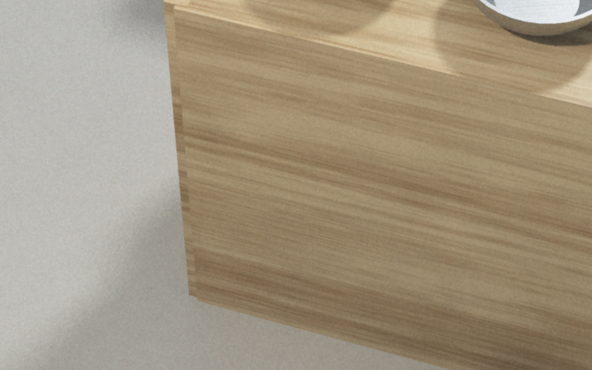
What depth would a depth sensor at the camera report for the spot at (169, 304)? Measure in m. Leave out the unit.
1.53

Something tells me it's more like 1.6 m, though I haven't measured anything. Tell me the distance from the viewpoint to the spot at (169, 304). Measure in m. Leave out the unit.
1.53

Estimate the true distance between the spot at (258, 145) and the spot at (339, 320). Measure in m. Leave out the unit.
0.21

